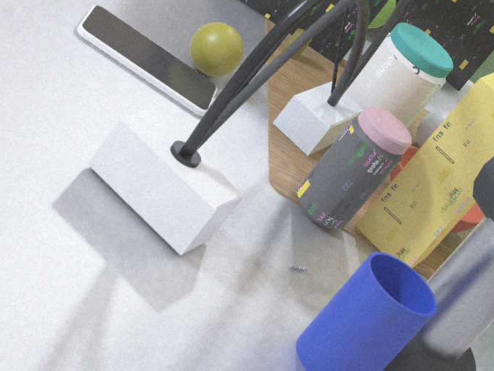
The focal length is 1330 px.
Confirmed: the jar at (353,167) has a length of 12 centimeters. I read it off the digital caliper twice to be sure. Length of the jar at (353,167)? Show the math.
Actual span ~ 12.0 cm (your figure)
Answer: 12.0 cm
